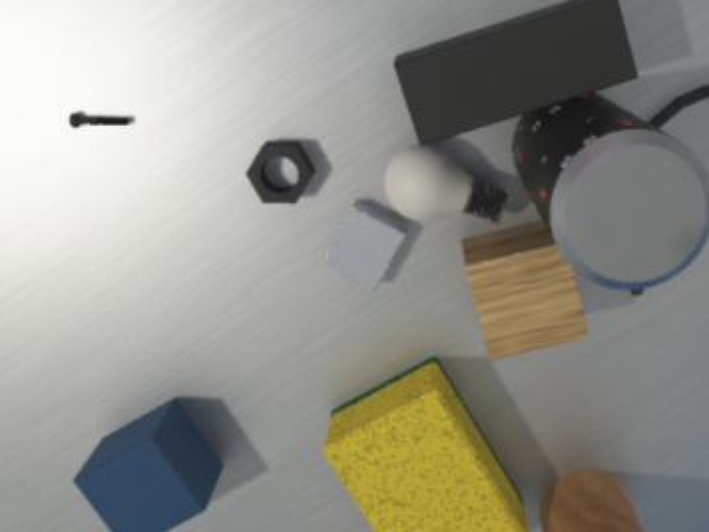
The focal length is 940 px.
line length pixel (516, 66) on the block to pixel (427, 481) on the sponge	18.8 centimetres
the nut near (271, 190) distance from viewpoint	42.1 centimetres
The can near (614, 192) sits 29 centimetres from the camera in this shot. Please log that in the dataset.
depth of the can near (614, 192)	29 centimetres
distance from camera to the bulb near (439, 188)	39.8 centimetres
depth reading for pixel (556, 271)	39.3 centimetres
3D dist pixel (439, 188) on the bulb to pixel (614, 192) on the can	11.8 centimetres
